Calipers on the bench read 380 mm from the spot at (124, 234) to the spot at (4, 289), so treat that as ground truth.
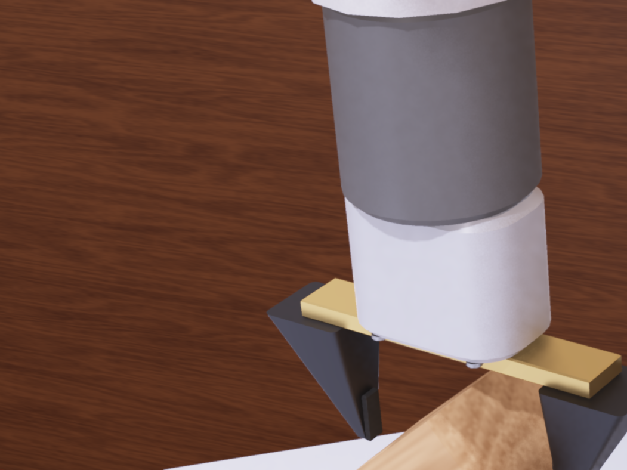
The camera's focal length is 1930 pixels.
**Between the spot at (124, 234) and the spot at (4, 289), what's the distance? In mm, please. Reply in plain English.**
The spot at (124, 234) and the spot at (4, 289) are 380 mm apart.

